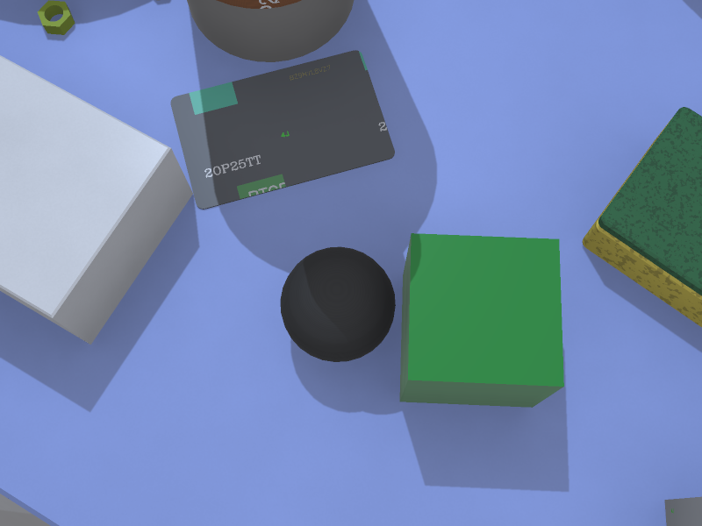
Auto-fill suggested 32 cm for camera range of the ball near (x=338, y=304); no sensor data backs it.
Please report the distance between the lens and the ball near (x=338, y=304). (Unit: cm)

Somewhere near 29.2 cm.

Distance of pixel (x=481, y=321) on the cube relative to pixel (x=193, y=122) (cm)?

I'd say 15.7 cm.

